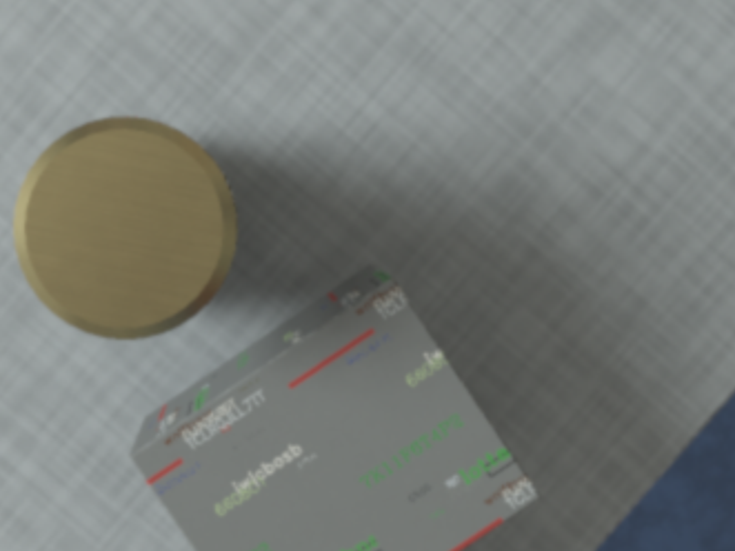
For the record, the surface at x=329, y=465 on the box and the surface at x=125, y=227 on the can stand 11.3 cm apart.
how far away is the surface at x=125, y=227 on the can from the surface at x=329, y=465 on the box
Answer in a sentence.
I get 11.3 cm.

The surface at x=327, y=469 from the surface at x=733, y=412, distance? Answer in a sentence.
I get 113 cm.

